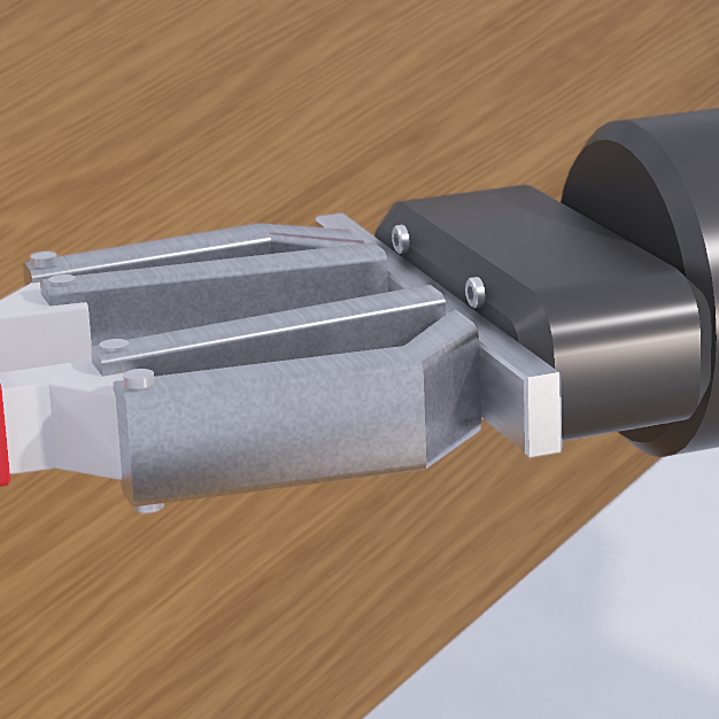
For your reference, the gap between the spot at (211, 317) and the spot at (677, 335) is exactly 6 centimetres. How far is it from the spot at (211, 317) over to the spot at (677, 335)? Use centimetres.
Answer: 6 centimetres
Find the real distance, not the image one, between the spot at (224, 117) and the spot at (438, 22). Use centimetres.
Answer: 19 centimetres
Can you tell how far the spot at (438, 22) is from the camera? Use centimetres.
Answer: 163 centimetres
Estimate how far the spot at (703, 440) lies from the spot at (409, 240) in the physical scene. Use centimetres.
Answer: 5 centimetres
